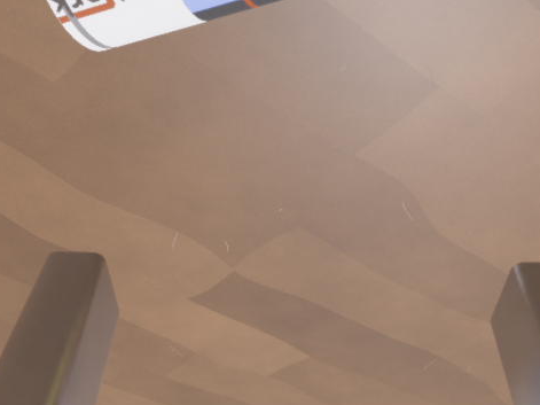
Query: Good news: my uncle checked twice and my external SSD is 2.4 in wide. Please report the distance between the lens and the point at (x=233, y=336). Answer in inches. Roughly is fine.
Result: 12
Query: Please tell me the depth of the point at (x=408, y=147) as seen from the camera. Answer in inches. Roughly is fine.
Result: 8
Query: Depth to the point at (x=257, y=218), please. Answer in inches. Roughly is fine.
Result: 9
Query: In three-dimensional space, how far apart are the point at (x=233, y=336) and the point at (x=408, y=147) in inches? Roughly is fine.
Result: 6
